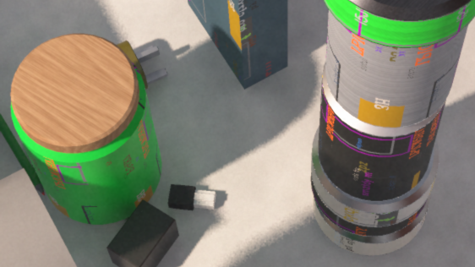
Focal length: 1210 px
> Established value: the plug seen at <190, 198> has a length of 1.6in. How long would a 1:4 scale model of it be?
Going by the figure you gave, it's 0.4in.
